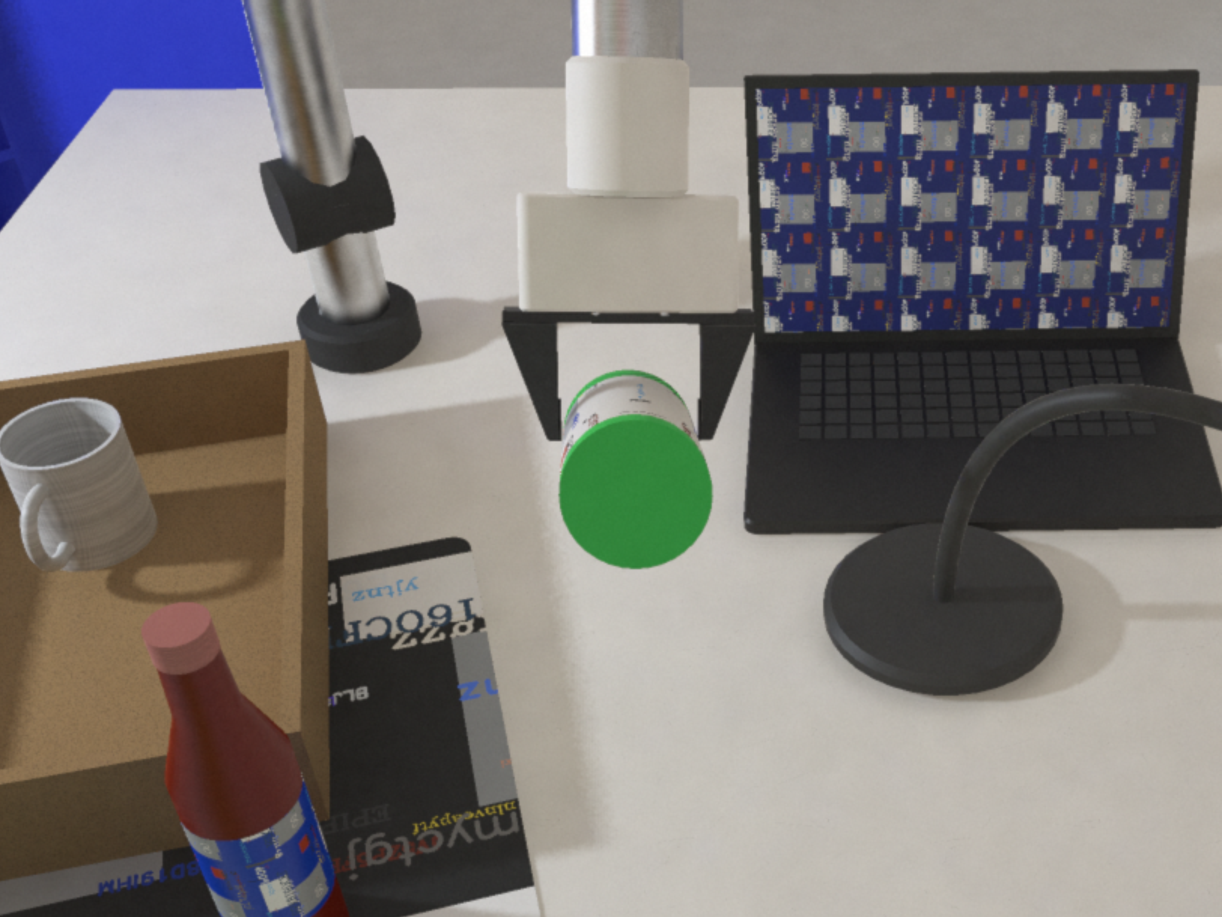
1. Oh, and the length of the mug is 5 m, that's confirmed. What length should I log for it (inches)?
About 5 inches, going by the photo. Is 5 m a typo?
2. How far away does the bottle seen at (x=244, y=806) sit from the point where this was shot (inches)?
31 inches
